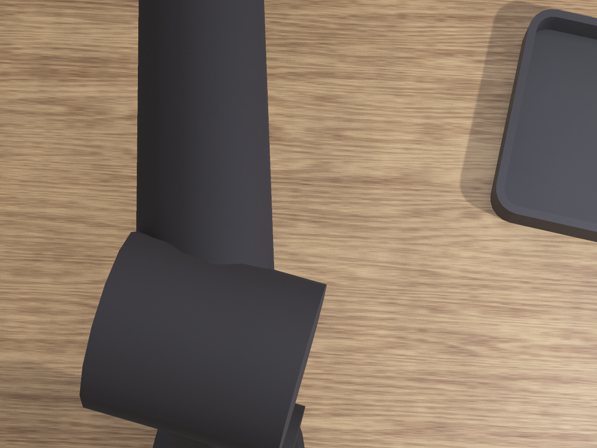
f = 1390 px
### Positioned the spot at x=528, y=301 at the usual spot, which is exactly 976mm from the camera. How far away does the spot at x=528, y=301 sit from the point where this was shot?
976mm

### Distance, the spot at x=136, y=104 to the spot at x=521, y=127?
277mm

